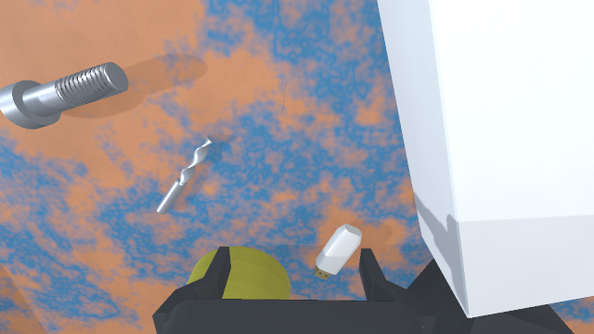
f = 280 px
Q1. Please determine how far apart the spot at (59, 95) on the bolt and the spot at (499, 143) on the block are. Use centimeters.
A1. about 20 centimetres

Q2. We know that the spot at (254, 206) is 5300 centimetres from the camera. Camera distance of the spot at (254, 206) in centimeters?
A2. 5300 centimetres can't be right. It looks like about 19 centimetres.

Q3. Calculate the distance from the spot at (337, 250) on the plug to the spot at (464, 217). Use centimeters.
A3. about 10 centimetres

